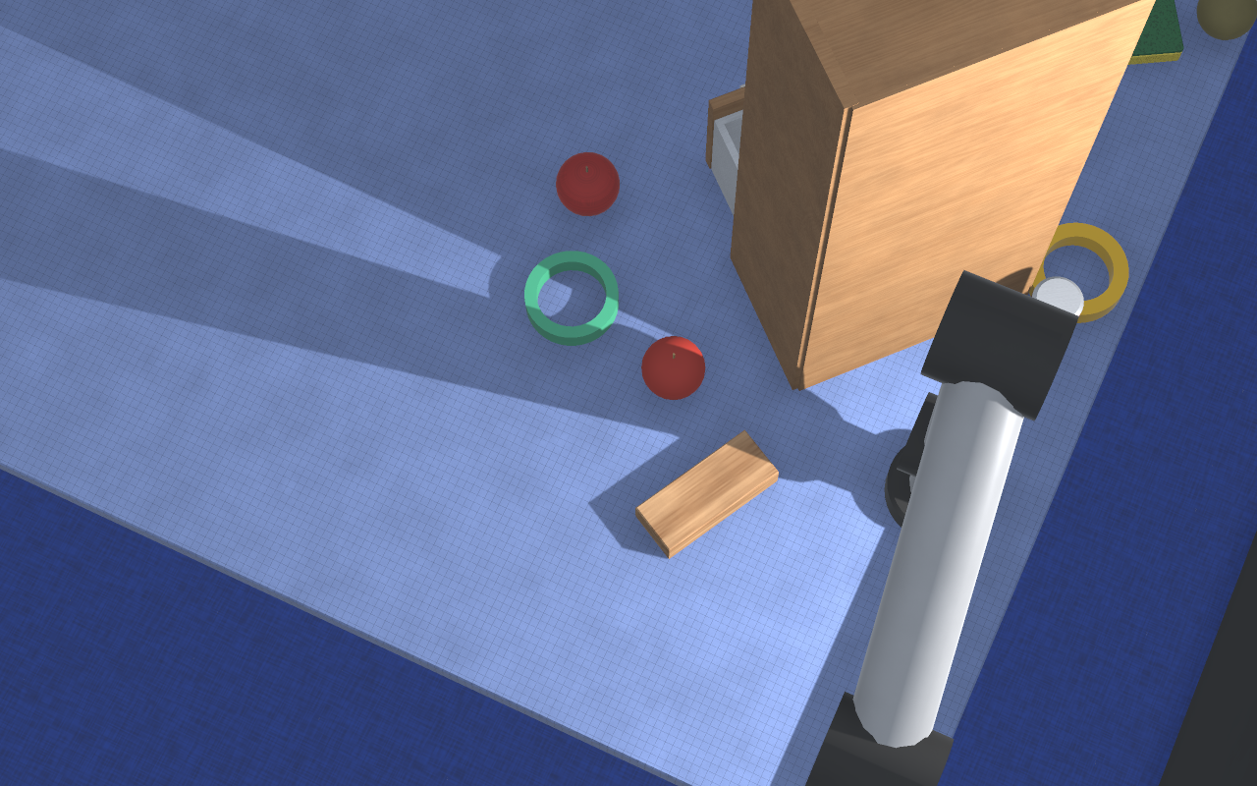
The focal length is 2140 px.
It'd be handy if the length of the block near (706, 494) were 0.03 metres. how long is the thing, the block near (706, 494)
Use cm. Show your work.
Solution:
Distance ≈ 223.5 cm
Endpoints: (650, 534), (763, 453)
Apparent span = √((763 − 650)² + (534 − 453)²) = 139 px
Physical span = distance × apparent span / focal length = 223.5 × 139 / 2140 = 14.5 cm
